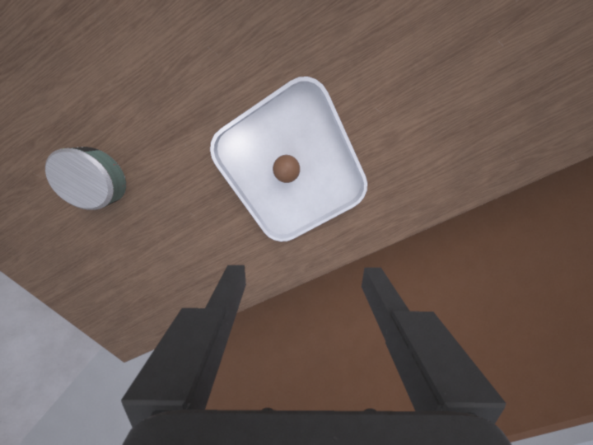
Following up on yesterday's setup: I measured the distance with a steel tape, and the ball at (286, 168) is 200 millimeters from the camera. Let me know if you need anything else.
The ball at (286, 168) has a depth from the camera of 200 millimeters.
